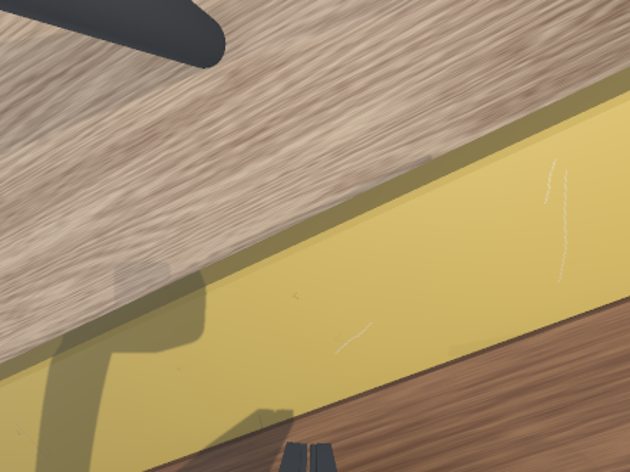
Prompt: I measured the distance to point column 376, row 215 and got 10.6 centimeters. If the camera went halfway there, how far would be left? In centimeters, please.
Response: 5.3 centimeters

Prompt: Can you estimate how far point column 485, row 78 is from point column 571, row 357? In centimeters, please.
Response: 65.2 centimeters

